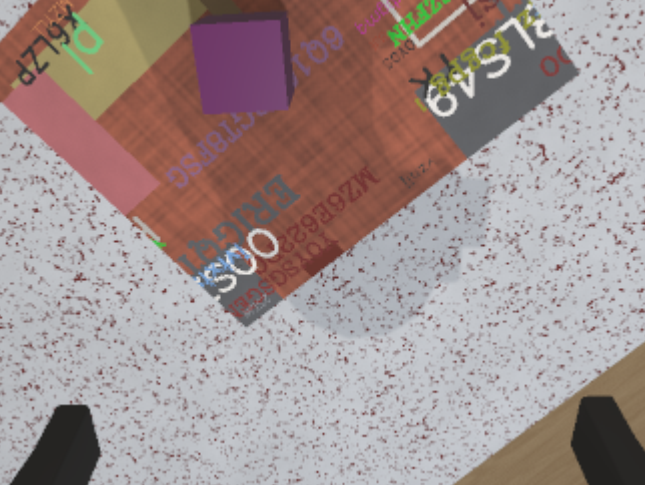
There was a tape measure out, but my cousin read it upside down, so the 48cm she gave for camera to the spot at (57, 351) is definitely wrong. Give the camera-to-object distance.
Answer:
It's 52.8cm away.
